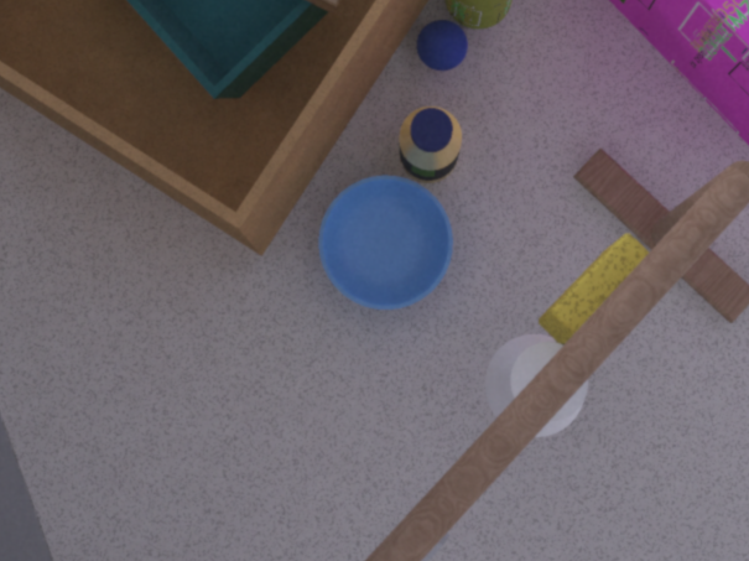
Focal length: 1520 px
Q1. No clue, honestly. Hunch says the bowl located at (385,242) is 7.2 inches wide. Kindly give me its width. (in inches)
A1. 4

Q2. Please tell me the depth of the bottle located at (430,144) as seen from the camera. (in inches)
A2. 42.1

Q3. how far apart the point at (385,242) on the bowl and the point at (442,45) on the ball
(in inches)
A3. 6.1

